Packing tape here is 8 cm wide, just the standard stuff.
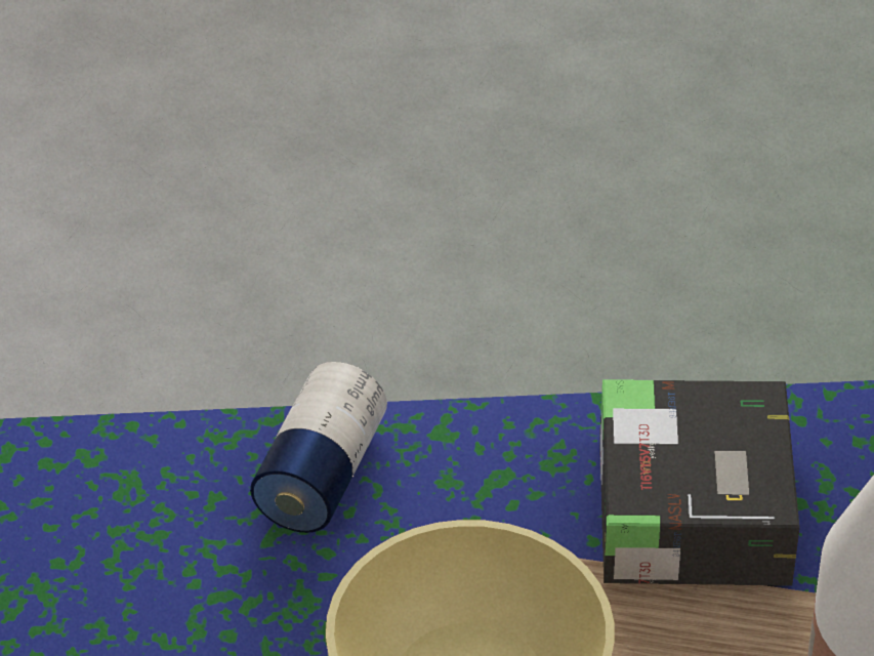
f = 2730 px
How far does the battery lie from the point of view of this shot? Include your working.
Actual size ≈ 3.2 cm
Endpoints: (281, 427), (356, 466)
Apparent size = √((356 − 281)² + (466 − 427)²) = 85 px
Depth = focal length × actual size ÷ apparent size = 2730 × 3.2 ÷ 85 = 102.8 cm
